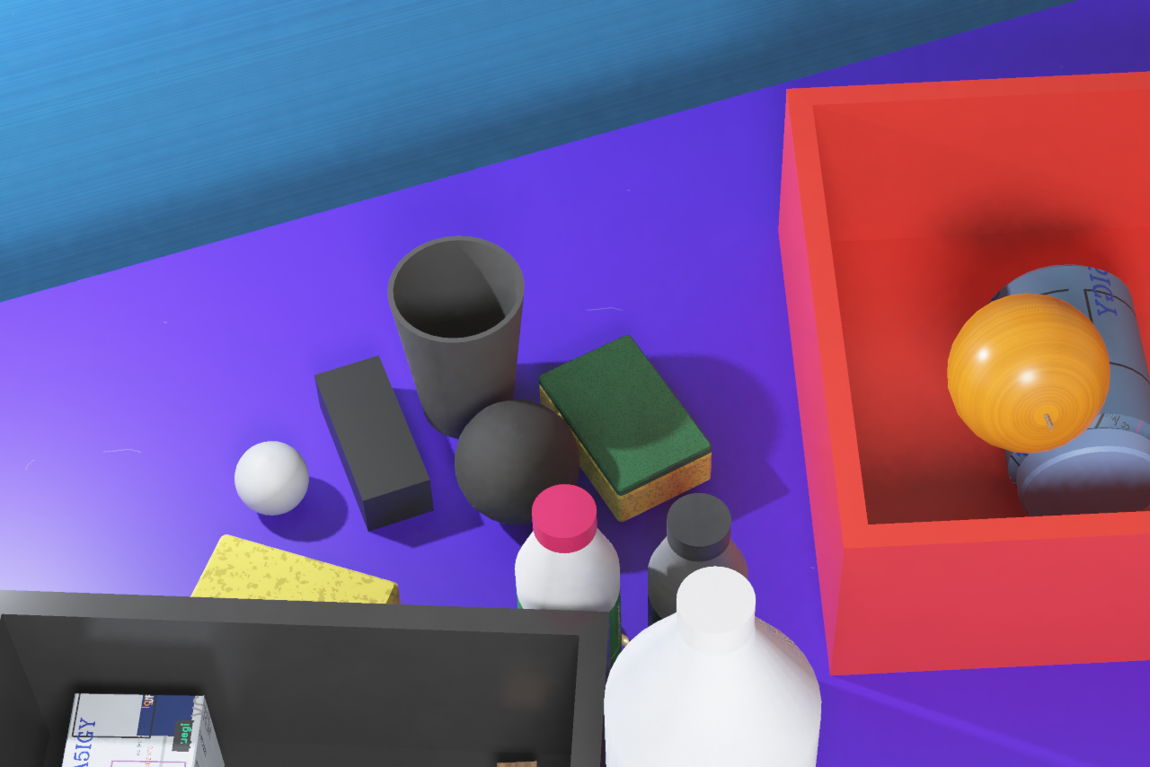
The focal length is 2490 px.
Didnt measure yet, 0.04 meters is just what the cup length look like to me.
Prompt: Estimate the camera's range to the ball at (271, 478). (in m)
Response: 1.32 meters

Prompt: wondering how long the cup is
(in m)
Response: 0.09 meters

